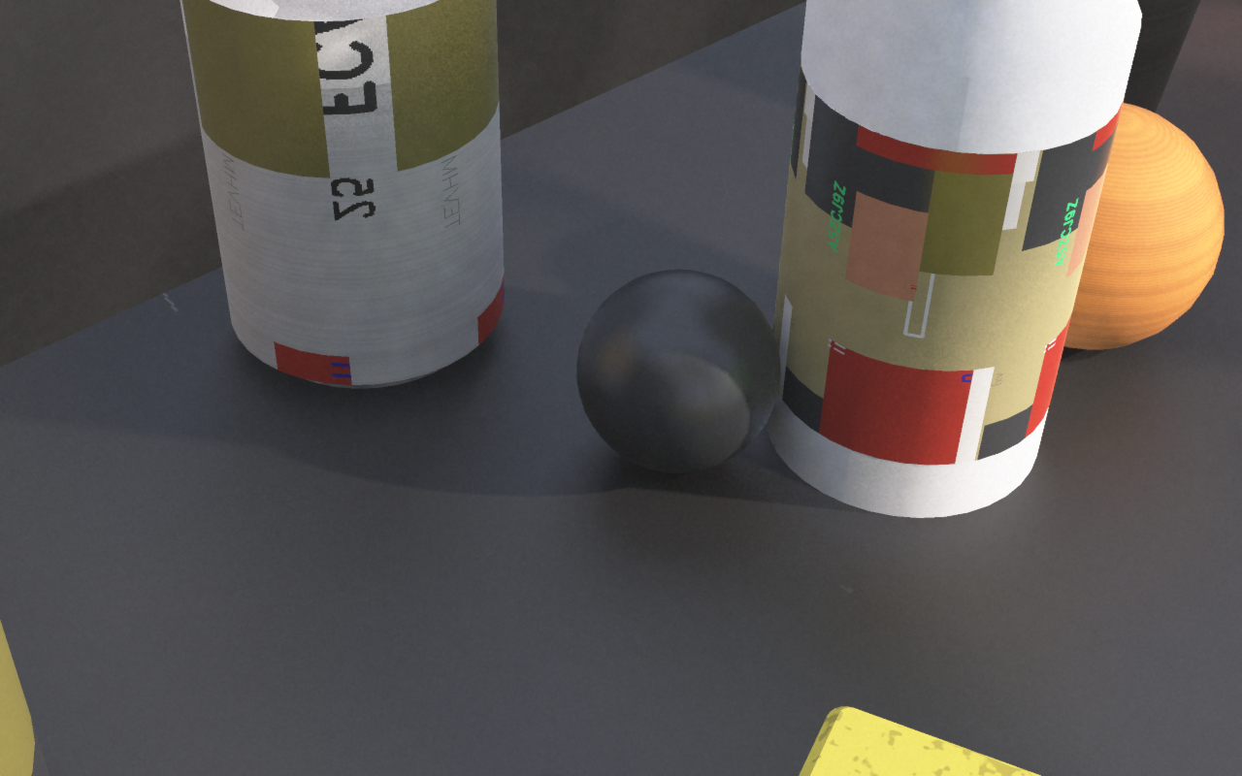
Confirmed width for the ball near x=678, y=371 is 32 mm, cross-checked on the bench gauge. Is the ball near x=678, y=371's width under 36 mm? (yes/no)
yes
